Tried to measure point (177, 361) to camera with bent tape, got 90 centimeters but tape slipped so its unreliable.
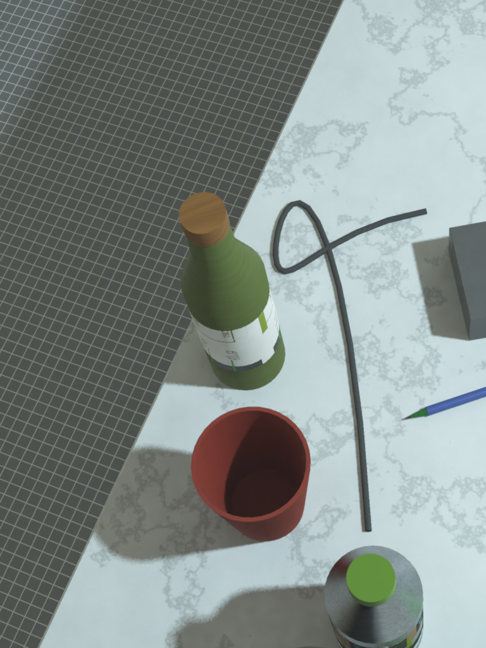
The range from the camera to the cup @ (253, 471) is 99 centimeters.
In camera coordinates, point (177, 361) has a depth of 104 centimeters.
